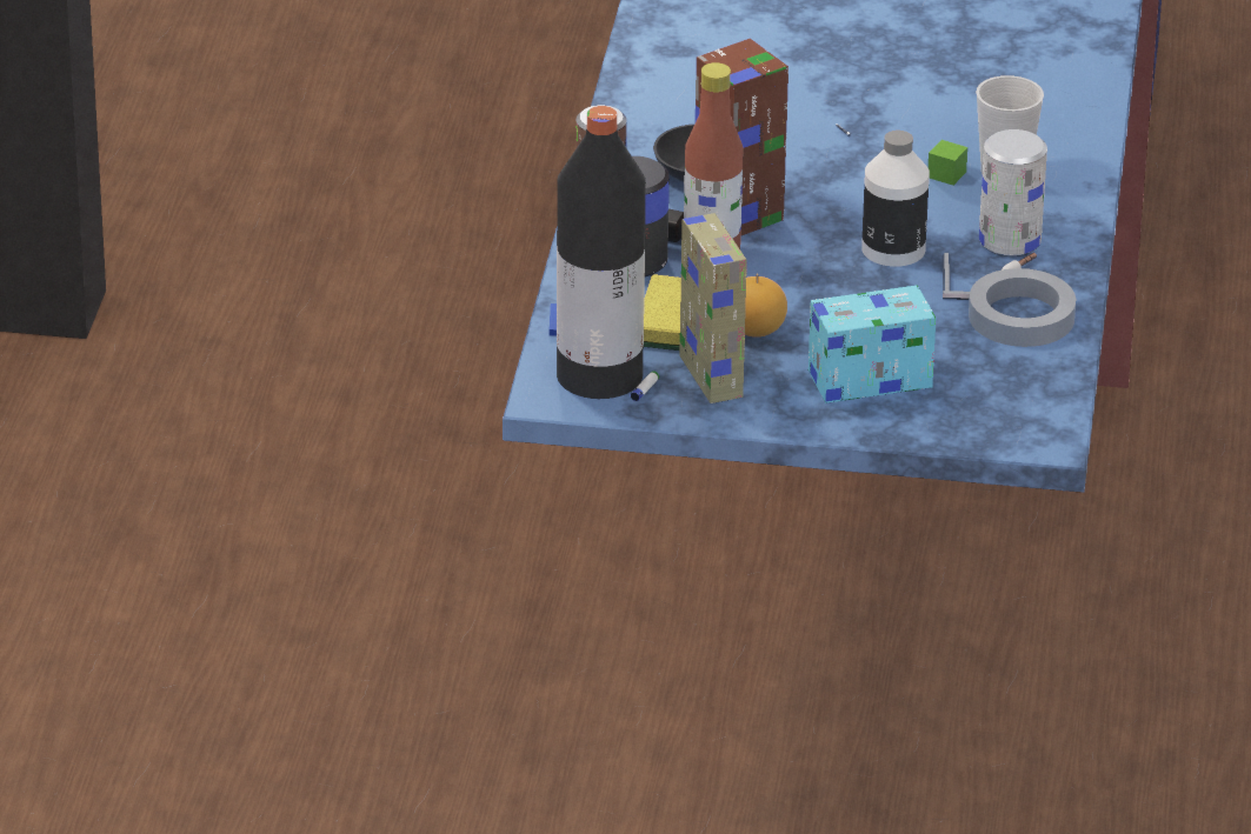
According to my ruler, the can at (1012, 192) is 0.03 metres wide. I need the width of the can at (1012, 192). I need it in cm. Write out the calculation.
Physical size = 3.0 cm, as given
There's nothing to calculate: the width is 3.0 cm.
